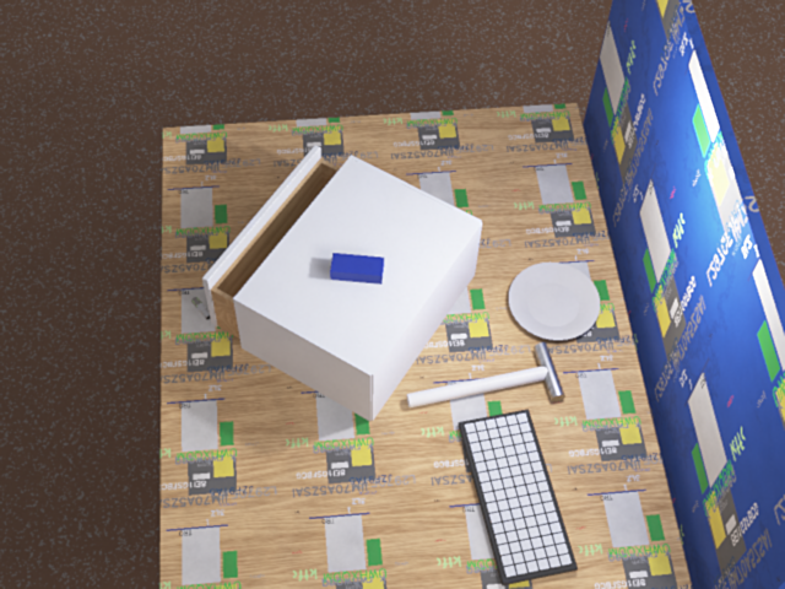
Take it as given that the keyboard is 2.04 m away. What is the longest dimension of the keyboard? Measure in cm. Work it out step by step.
Distance from the camera = 204.0 cm, as given
Edges: (495, 414), (539, 576)
Apparent span = √((539 - 495)² + (576 - 414)²) = 168 px
Focal length ≈ 1190 px
Actual span = distance from the camera × apparent span / focal length = 204.0 × 168 / 1190 = 28.8 cm
